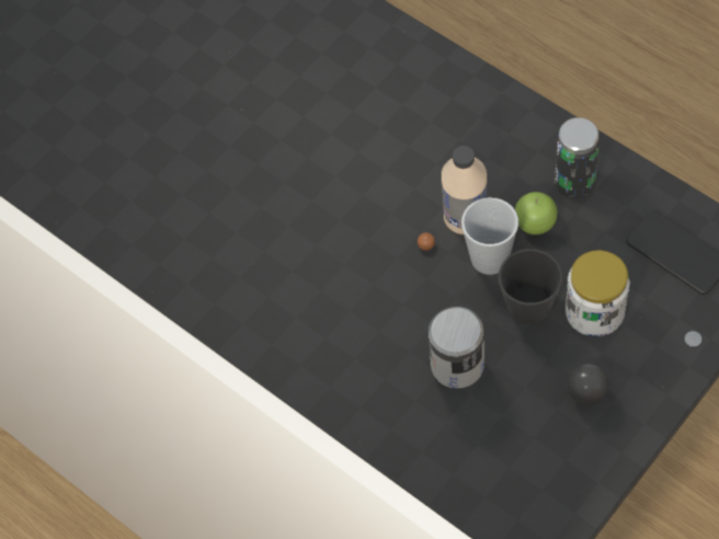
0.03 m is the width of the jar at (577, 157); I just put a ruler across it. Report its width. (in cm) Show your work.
True span = 3.0 cm (your figure)
Answer: 3.0 cm
